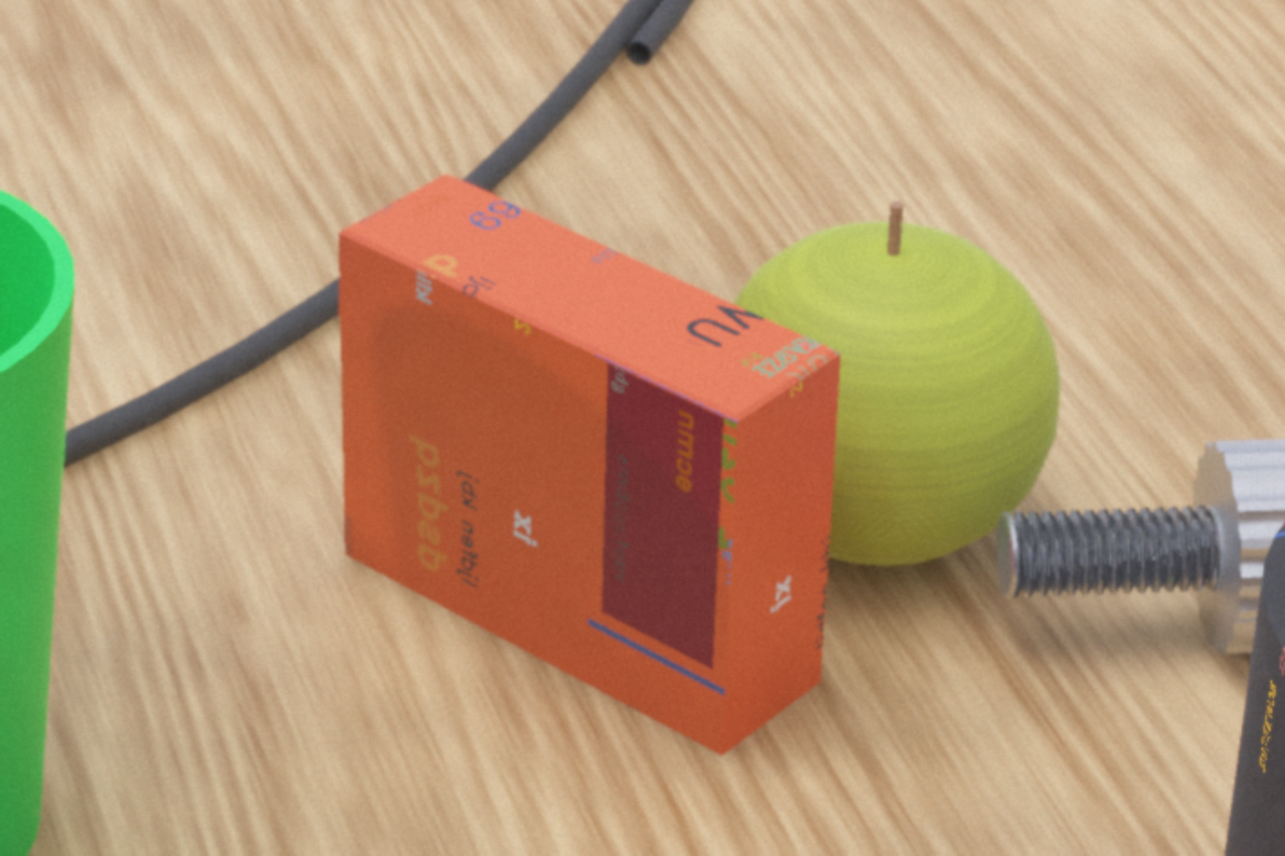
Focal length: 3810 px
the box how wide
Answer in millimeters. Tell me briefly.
96 mm
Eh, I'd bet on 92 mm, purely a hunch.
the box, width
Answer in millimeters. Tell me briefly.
Probably around 96 mm.
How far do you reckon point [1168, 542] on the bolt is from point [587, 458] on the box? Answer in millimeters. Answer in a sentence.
It comes to 107 mm.
